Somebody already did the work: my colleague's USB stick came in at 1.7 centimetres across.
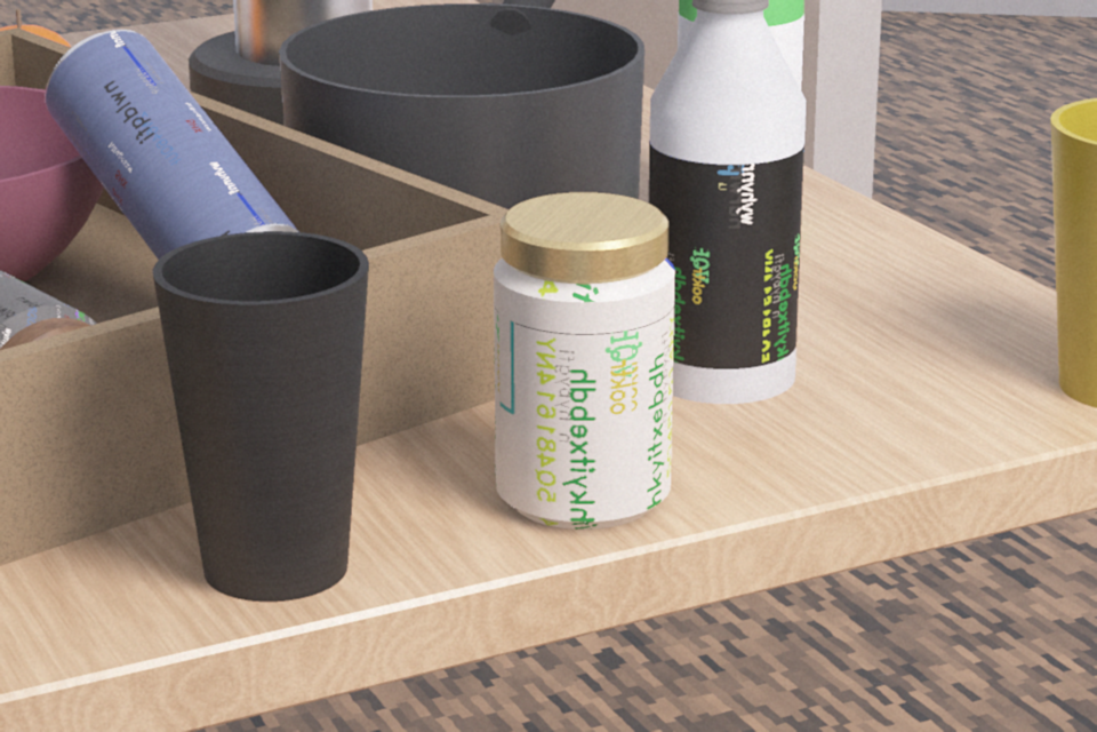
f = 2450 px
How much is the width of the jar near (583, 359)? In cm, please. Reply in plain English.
Approximately 6.3 centimetres.
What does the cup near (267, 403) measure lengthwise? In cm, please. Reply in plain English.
around 12.6 centimetres
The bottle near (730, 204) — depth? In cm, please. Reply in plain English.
That's 95.9 centimetres.
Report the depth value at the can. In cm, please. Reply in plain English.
It's about 101.3 centimetres away.
